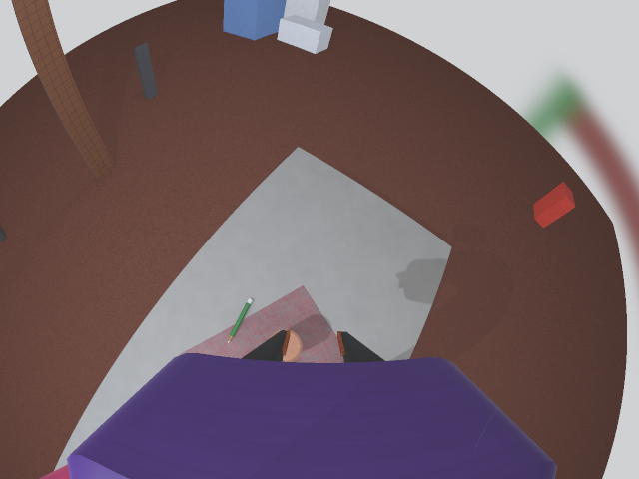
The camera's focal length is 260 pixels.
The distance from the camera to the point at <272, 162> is 1505 mm.
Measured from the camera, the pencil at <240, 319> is 493 mm away.
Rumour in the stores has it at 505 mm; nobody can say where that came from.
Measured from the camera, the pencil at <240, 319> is 493 mm away.
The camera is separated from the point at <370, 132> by 1817 mm.
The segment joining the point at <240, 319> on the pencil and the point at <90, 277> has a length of 1134 mm.
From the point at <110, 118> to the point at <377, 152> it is 2053 mm.
